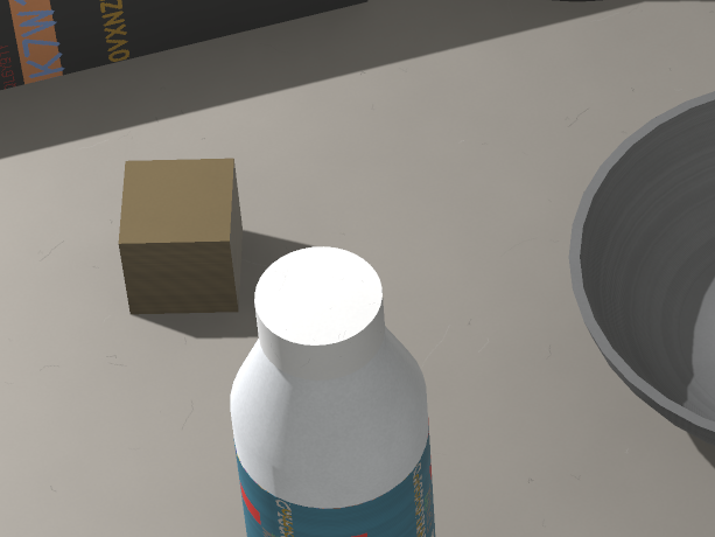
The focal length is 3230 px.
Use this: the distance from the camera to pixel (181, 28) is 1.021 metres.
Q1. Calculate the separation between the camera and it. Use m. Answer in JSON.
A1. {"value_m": 1.021}

